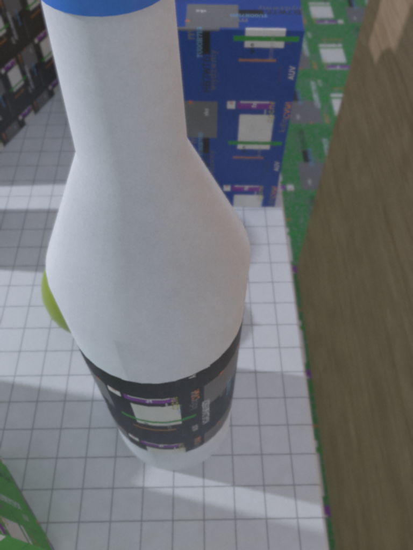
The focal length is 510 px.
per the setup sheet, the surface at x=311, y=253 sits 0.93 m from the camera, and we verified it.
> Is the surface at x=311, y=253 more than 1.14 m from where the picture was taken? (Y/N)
N.
